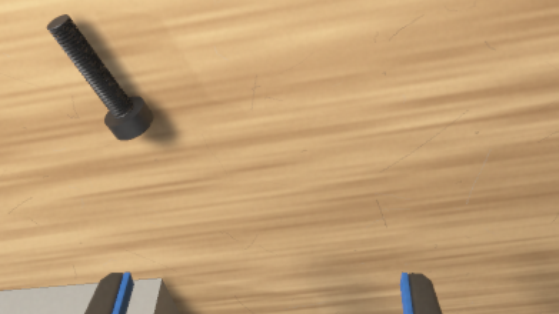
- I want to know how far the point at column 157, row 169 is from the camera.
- 18.1 centimeters.
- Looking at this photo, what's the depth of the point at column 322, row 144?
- 17.2 centimeters.
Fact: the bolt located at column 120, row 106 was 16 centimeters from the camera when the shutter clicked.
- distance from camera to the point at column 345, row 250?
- 21.1 centimeters.
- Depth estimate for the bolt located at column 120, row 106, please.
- 16 centimeters.
